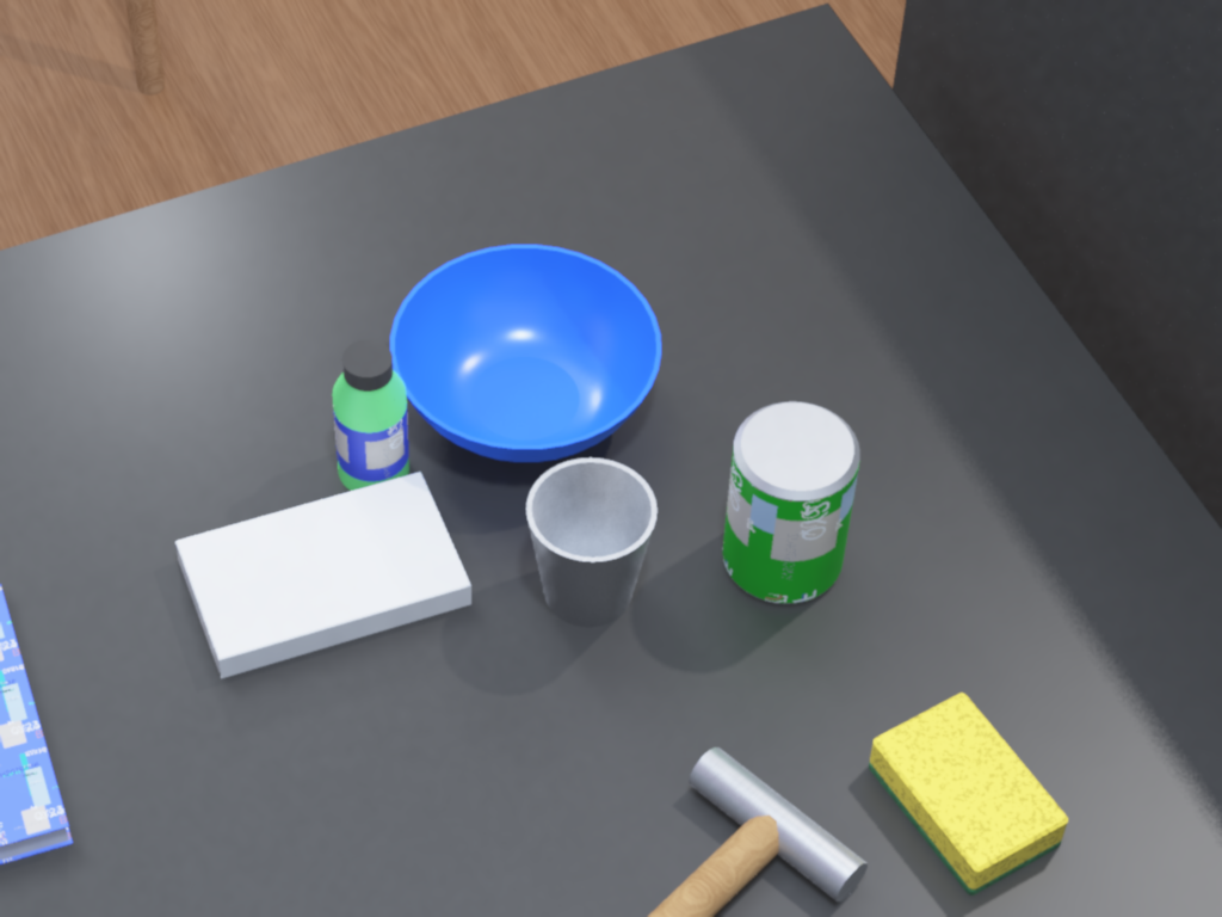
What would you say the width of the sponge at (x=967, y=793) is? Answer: approximately 7cm
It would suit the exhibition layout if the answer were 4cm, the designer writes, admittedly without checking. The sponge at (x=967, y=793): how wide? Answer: approximately 7cm
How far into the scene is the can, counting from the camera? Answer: approximately 157cm
